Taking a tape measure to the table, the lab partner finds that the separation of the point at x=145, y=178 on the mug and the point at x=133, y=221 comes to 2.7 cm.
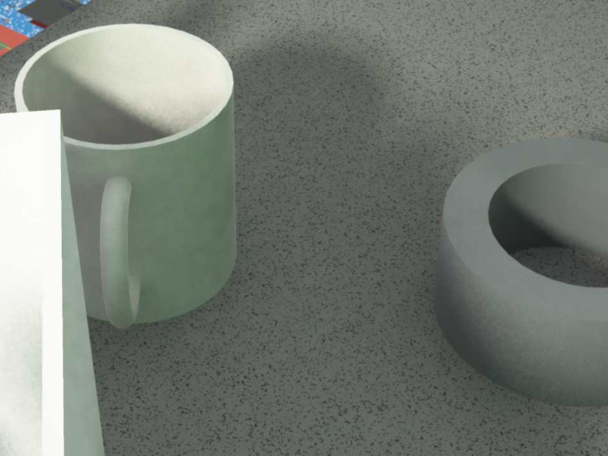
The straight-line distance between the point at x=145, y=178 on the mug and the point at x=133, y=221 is 2.7 cm.
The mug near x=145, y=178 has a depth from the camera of 60.7 cm.
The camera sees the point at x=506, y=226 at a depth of 69.6 cm.
